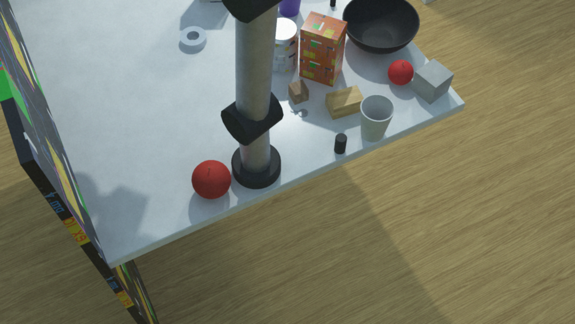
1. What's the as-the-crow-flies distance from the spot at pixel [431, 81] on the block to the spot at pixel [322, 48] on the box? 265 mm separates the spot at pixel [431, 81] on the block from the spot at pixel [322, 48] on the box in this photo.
265 mm
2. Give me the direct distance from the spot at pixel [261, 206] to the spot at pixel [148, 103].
about 909 mm
